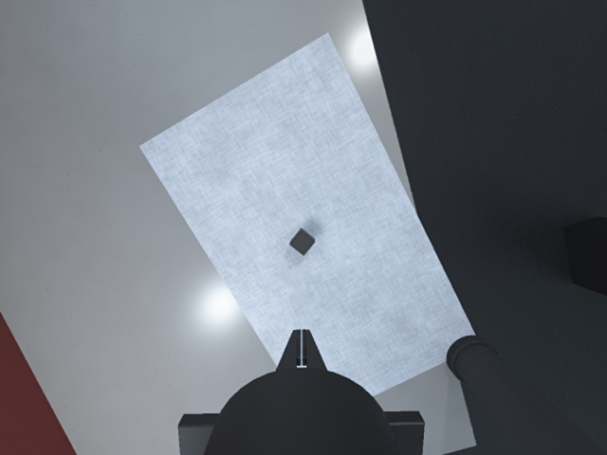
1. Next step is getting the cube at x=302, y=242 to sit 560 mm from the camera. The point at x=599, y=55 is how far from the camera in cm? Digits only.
114.9
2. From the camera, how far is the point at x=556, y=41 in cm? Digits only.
114
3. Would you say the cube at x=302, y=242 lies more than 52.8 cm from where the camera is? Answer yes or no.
no
